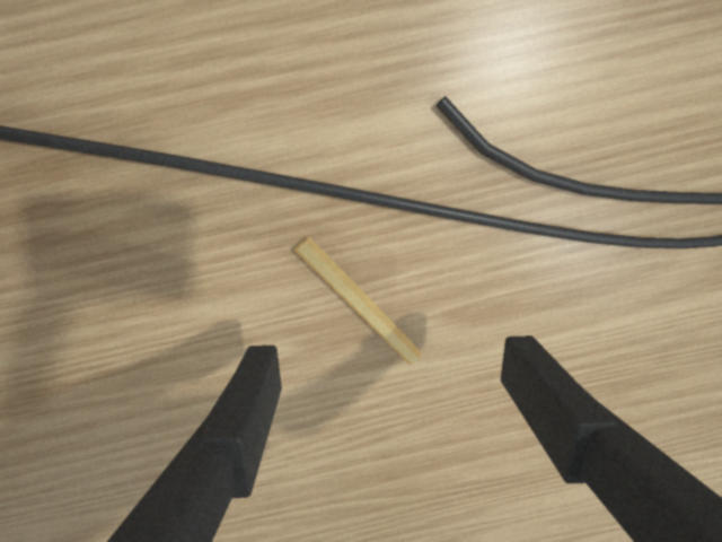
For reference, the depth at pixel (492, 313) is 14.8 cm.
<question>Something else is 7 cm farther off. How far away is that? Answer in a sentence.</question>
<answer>That comes to 21.8 cm.</answer>
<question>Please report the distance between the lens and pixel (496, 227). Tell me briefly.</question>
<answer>Depth: 13.2 cm.</answer>
